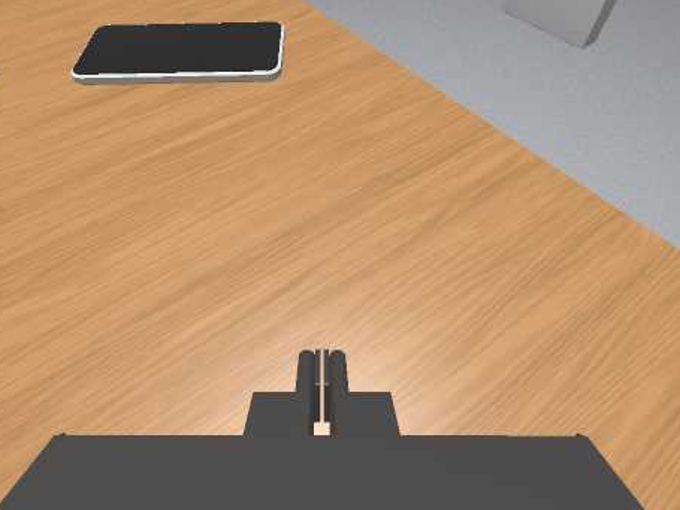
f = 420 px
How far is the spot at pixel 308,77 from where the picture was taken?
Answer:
31.7 cm
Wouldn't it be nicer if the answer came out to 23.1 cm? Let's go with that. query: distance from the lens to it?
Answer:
31.7 cm
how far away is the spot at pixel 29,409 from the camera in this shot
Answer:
17.4 cm
